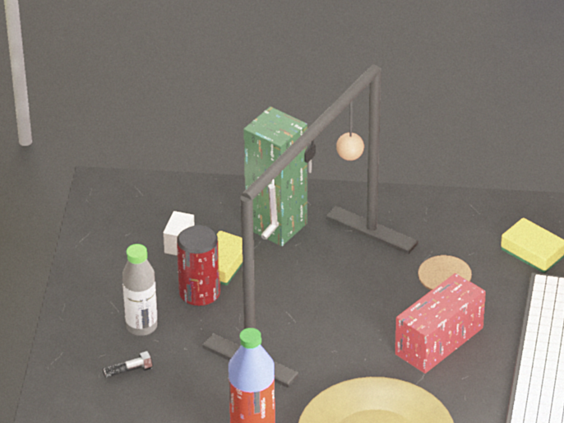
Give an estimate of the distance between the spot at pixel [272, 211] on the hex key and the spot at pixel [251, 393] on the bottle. 0.28 m
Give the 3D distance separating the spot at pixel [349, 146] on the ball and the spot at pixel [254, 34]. 1.78 m
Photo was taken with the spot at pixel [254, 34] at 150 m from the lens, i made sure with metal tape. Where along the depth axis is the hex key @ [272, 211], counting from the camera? 3.54 m
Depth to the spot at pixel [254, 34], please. About 5.42 m, going by the photo. Is 150 m a typo?
